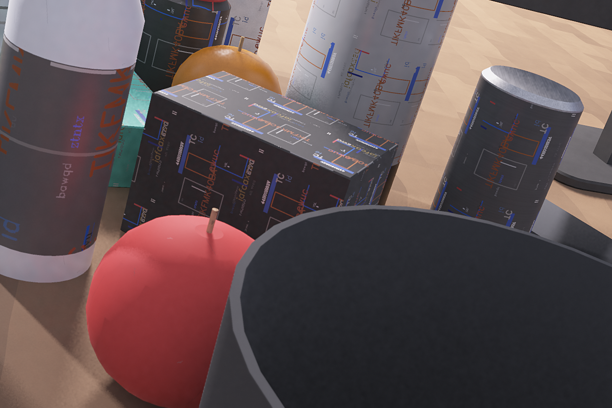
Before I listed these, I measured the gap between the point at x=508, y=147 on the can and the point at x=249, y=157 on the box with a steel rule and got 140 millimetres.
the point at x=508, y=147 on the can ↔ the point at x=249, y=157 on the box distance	140 millimetres
